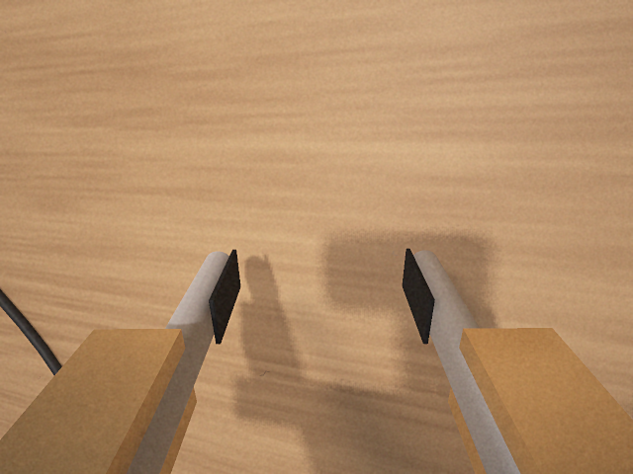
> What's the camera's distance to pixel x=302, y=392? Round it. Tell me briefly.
6 inches from the camera.
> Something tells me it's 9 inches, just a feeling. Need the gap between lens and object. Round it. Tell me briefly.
Approximately 6 inches.
